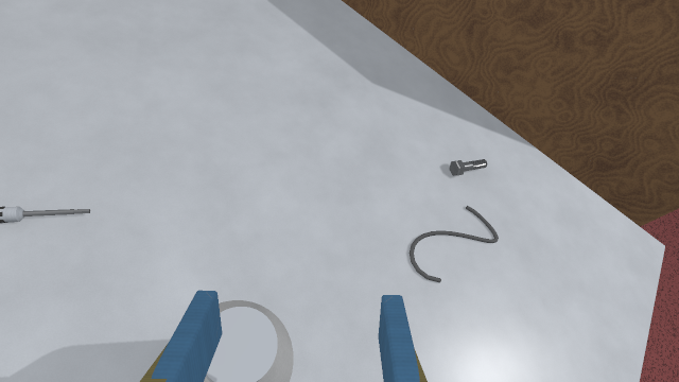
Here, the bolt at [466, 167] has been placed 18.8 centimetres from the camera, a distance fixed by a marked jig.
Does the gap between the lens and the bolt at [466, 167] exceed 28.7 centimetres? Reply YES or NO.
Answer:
NO
